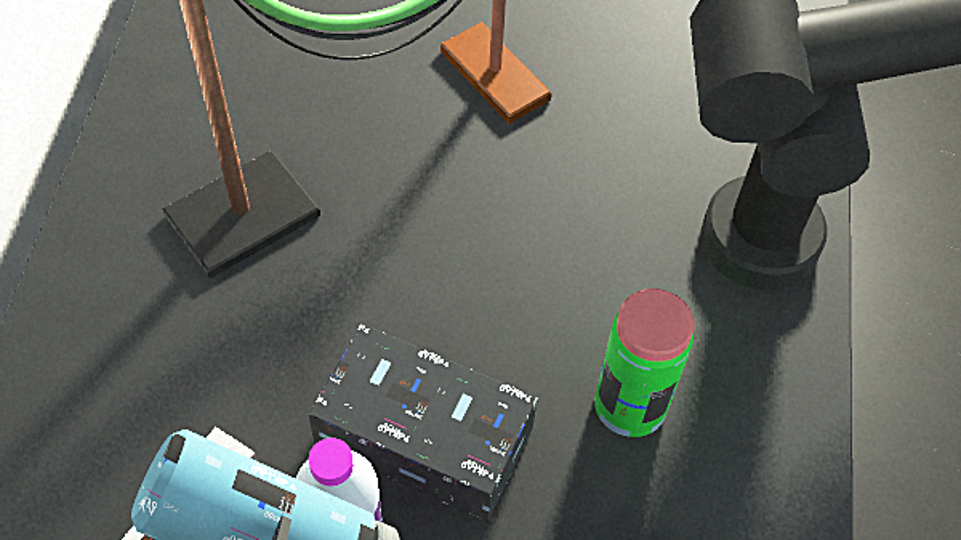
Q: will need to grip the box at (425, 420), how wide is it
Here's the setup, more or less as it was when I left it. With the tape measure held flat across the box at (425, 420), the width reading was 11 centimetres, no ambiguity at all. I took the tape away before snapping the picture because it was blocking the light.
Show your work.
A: Actual size ≈ 11.0 cm, as given
There's nothing to calculate: the width is 11.0 cm.
